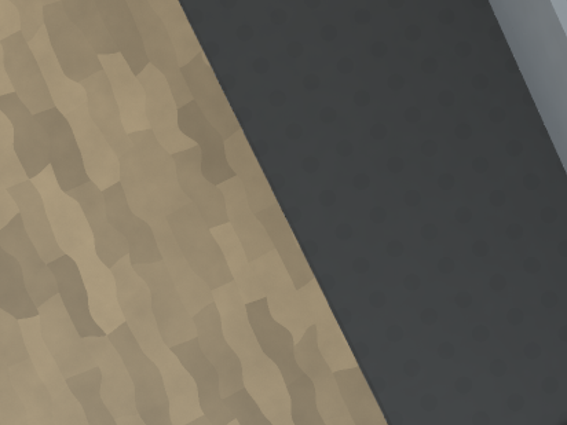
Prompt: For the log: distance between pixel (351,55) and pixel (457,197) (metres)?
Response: 0.1 m.

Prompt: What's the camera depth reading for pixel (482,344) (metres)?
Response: 1.31 m.

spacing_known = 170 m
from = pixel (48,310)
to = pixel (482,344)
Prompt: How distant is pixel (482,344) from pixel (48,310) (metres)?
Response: 170 m can't be right. It looks like about 0.81 m.

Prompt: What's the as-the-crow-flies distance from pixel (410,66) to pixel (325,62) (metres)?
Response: 0.05 m.

